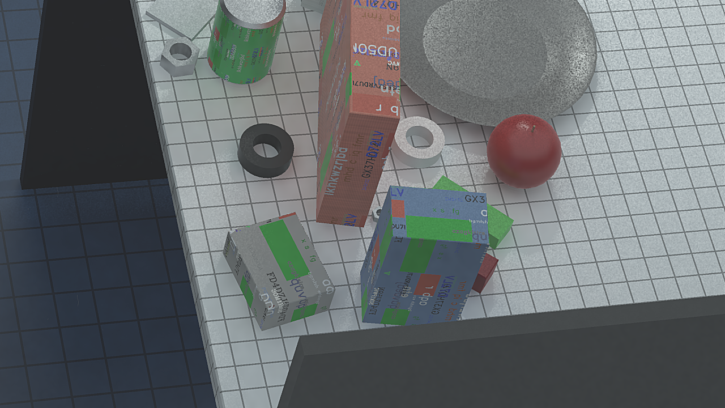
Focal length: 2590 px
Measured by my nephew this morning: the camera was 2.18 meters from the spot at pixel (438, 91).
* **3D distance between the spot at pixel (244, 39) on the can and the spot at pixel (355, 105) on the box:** 0.17 meters
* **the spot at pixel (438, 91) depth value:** 2.18 meters
